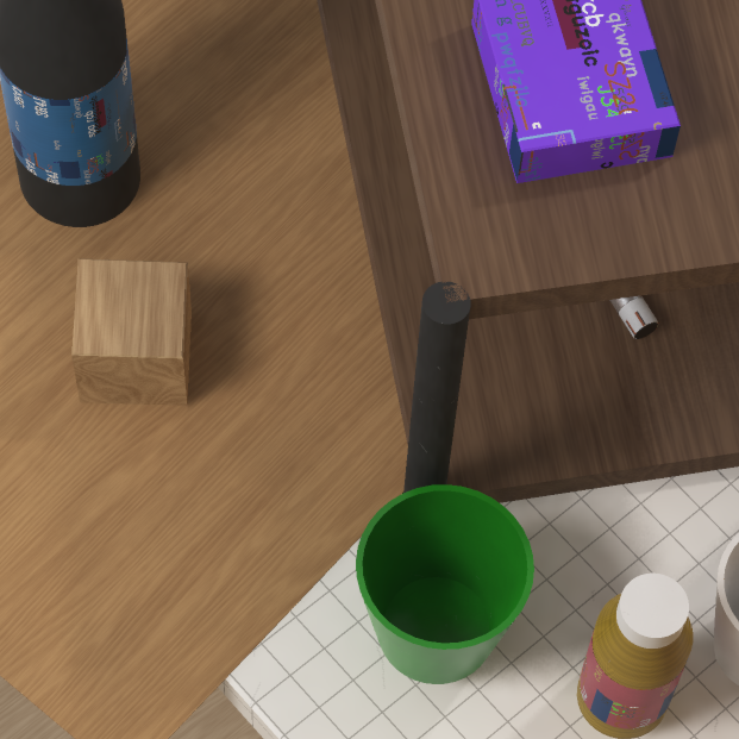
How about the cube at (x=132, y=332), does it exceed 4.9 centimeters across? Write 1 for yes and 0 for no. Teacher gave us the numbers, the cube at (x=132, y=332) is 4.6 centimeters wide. 0.
